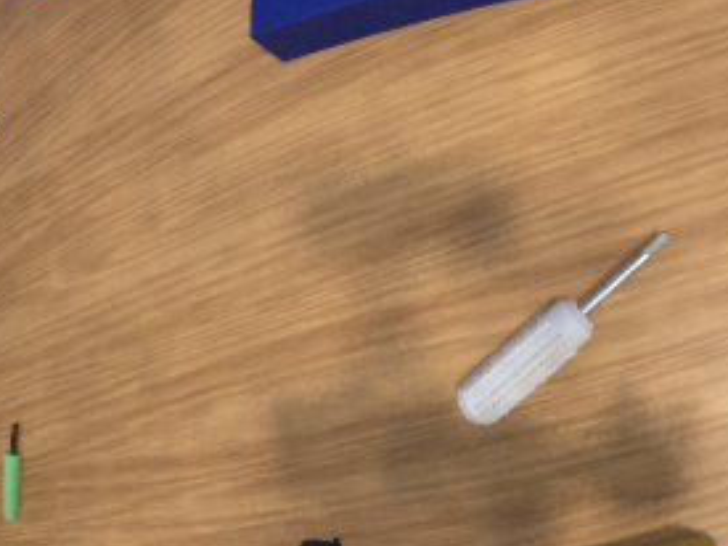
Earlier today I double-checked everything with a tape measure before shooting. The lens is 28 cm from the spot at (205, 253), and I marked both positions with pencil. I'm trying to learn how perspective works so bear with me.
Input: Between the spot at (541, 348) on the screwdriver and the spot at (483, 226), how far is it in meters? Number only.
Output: 0.051
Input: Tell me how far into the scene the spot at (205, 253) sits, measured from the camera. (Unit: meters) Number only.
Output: 0.28
